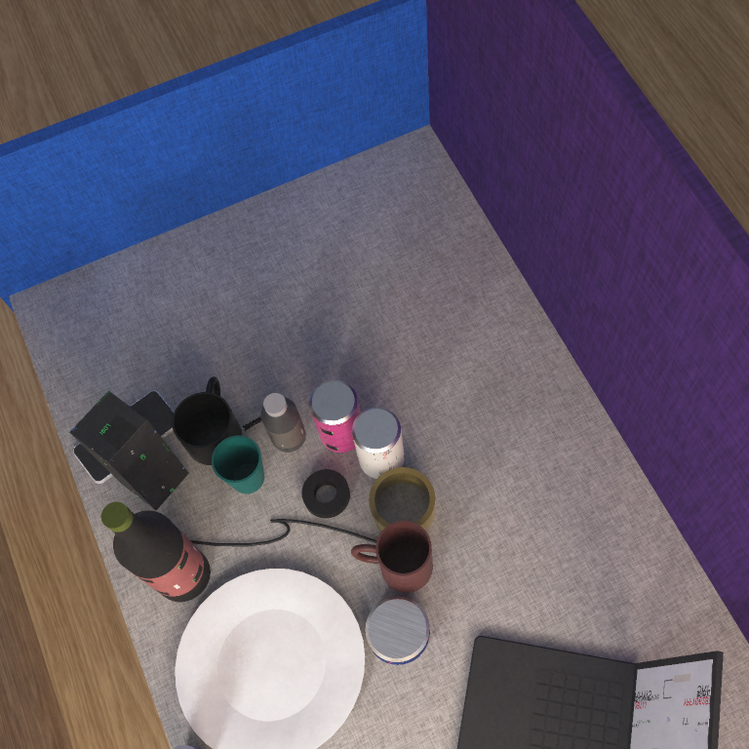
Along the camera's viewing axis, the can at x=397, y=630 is 4.2 ft out.
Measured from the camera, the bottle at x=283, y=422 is 4.3 ft away.
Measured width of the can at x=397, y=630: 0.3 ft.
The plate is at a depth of 4.6 ft.
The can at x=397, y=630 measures 0.3 ft across.
